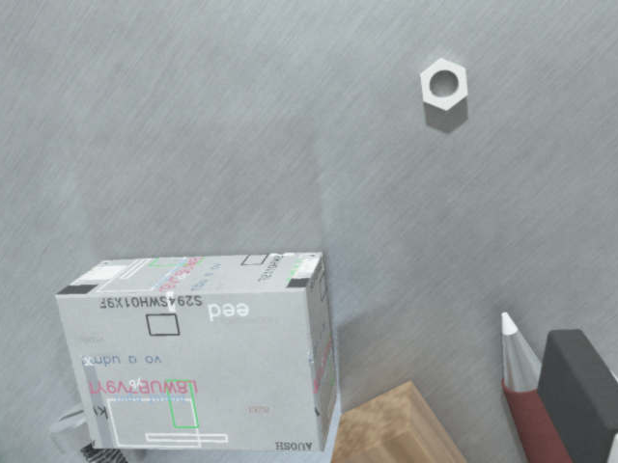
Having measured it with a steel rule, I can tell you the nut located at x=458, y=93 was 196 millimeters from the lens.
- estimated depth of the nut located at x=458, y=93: 196 millimeters
